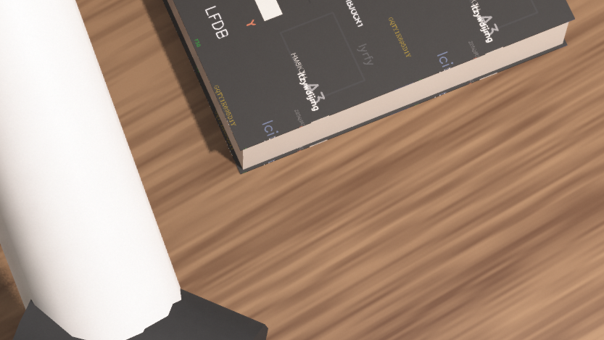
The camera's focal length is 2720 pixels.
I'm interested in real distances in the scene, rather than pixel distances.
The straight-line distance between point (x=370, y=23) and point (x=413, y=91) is 4 centimetres.
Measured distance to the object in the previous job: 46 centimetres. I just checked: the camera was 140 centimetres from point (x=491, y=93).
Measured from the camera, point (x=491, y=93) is 140 centimetres away.
